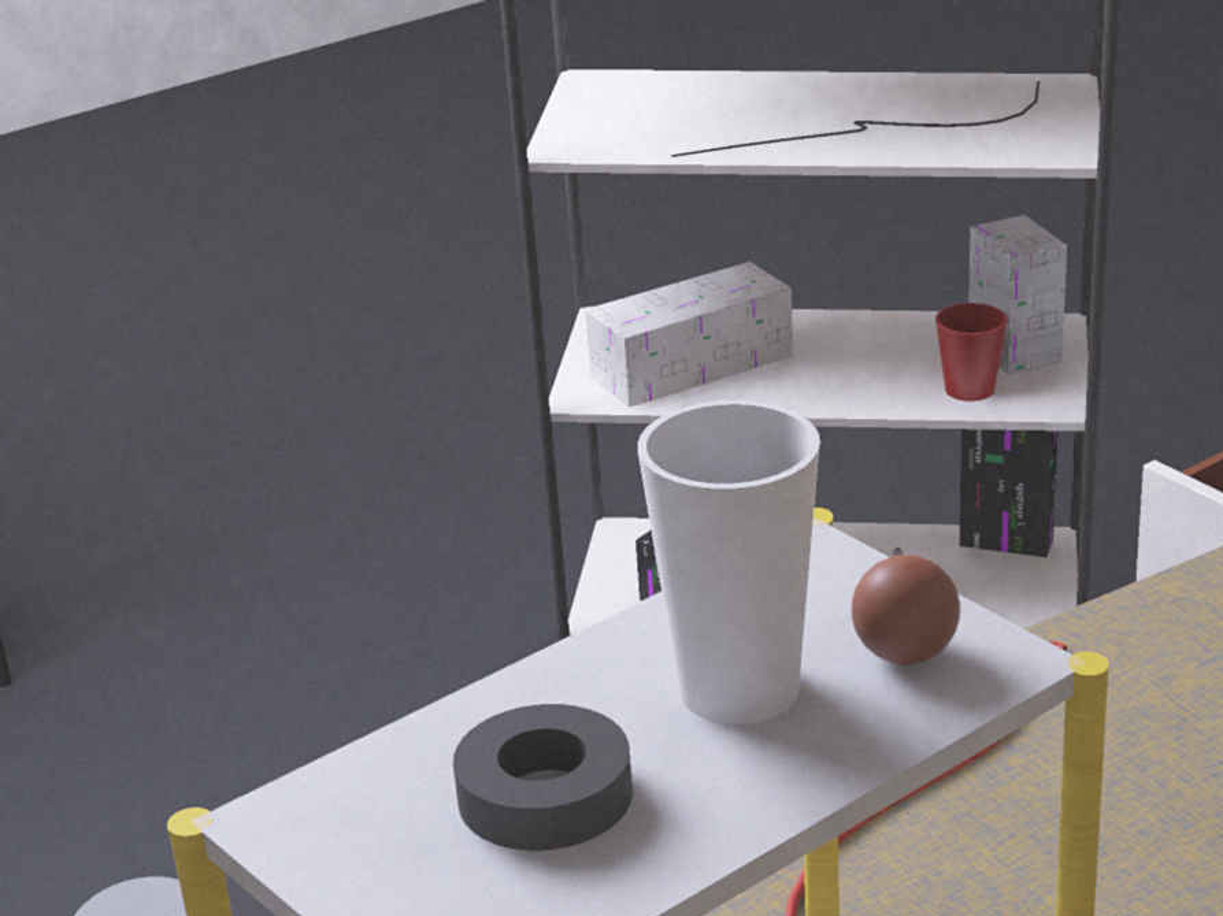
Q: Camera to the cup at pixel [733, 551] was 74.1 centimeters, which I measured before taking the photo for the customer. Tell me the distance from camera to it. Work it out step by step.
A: Depth ≈ 74.1 cm (given)
Answer: 74.1 cm
